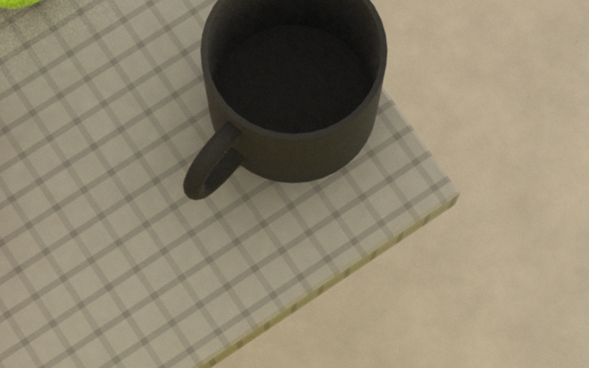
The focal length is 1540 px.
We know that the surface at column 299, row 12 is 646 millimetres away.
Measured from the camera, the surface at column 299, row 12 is 646 millimetres away.
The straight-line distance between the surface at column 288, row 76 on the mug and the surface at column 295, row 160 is 57 millimetres.
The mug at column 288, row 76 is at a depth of 655 millimetres.
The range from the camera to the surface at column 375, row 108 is 618 millimetres.
